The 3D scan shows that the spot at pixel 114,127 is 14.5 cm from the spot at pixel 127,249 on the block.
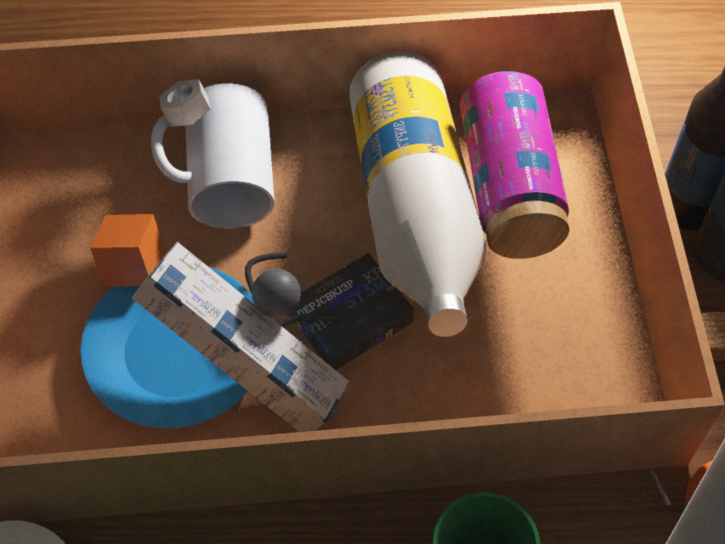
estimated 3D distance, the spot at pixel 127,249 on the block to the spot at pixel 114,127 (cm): 14.5
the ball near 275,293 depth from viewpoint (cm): 77.7
